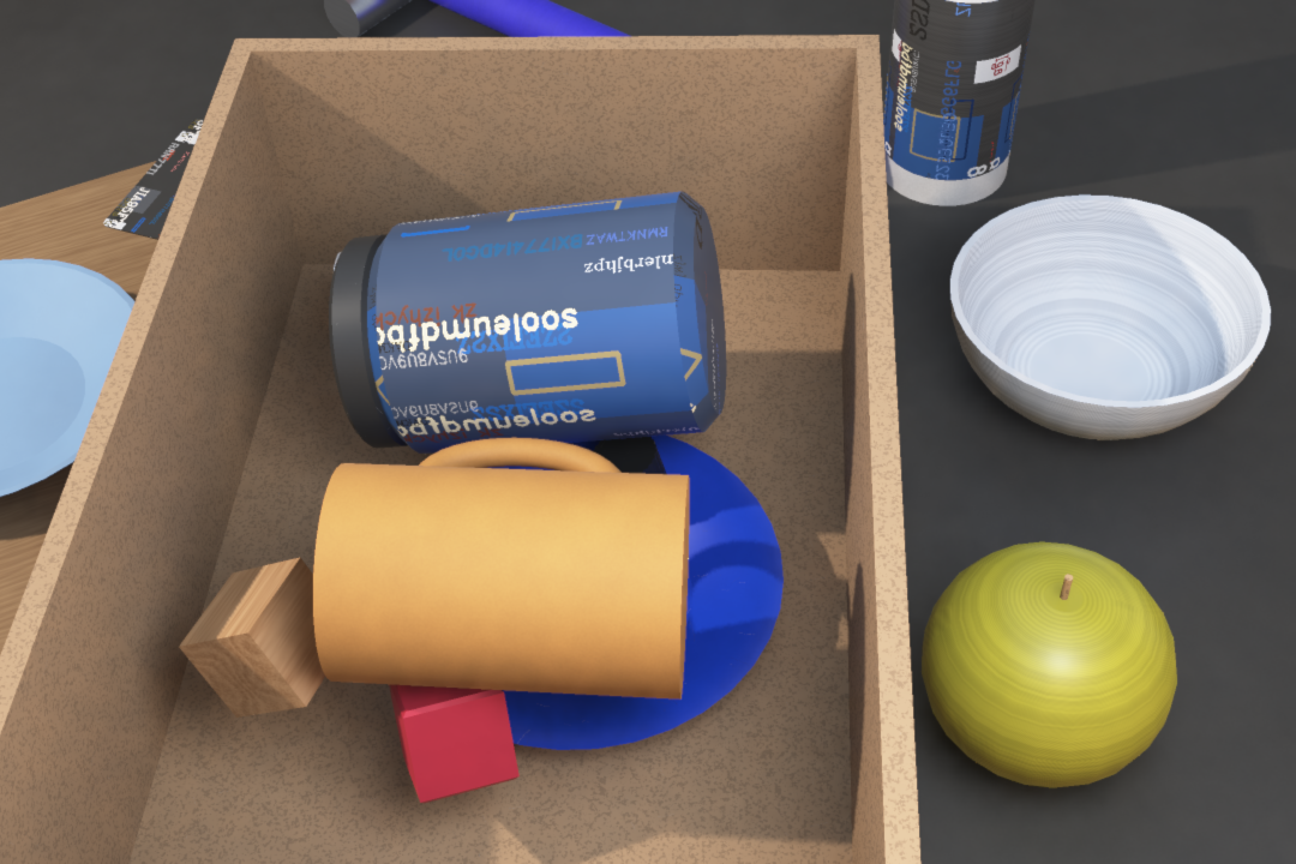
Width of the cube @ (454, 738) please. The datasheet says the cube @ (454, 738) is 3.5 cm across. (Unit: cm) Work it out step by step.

Actual size ≈ 3.5 cm, as given
Answer: 3.5 cm
